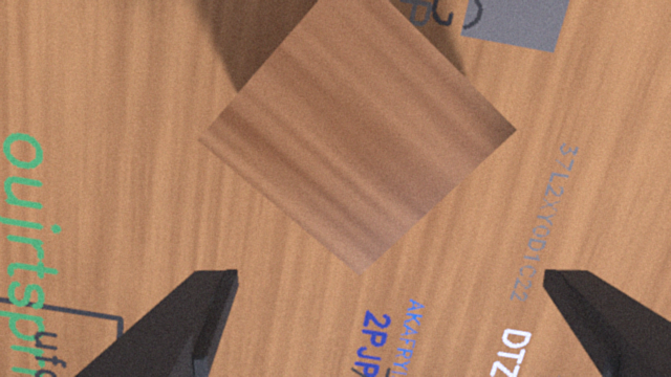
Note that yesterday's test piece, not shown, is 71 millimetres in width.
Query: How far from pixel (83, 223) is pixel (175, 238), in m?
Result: 0.028 m
